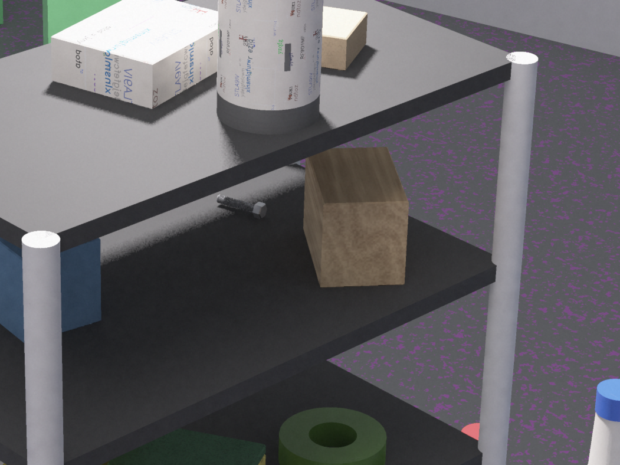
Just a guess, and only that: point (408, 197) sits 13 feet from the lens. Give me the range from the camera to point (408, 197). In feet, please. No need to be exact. 14 feet
